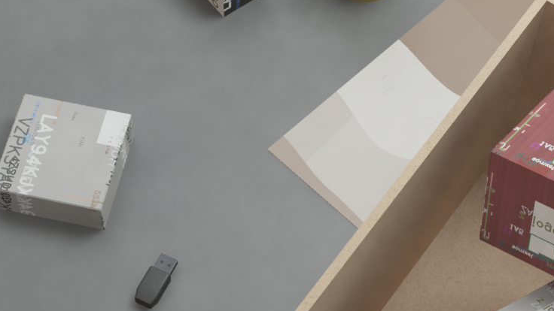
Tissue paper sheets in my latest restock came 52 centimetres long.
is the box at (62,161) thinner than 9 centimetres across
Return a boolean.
True

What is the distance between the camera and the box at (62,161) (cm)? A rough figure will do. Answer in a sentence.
I'd estimate 94 centimetres.

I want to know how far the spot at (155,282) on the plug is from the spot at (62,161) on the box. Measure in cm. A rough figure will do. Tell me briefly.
roughly 10 centimetres

